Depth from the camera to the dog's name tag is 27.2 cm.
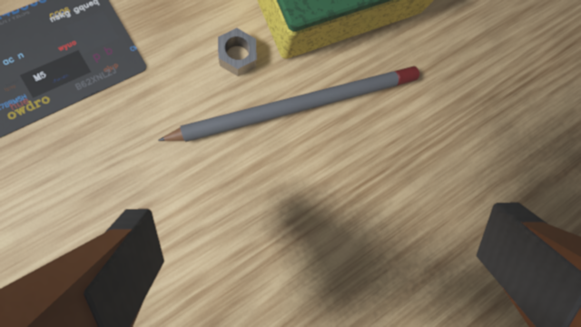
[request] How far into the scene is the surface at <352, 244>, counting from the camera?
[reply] 15.7 cm
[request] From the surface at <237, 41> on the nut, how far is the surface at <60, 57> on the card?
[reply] 8.7 cm
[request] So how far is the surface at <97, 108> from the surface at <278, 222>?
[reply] 10.8 cm
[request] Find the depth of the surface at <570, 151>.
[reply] 18.6 cm
